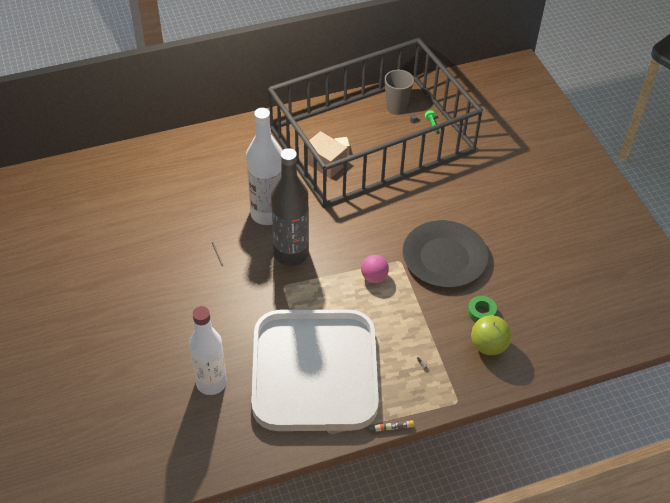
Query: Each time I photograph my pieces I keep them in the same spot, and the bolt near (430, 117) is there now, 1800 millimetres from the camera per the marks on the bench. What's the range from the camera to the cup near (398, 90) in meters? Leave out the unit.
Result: 1.77
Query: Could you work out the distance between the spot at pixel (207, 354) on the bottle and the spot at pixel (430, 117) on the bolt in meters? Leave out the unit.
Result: 0.67
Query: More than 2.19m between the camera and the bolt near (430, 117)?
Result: nope
